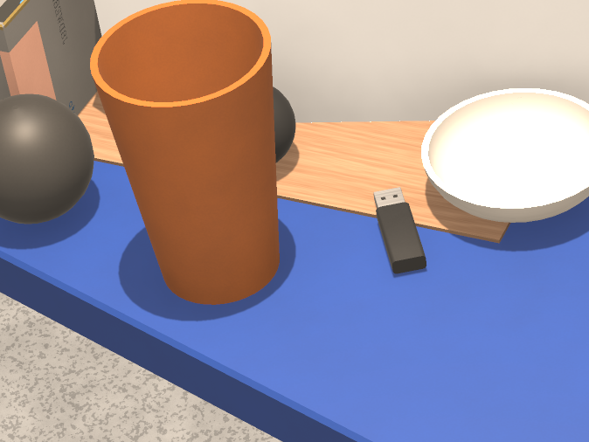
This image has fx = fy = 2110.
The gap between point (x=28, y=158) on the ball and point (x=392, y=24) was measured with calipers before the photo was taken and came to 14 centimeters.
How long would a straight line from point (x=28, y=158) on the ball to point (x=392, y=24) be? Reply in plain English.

The direct distance between point (x=28, y=158) on the ball and point (x=392, y=24) works out to 14 centimeters.

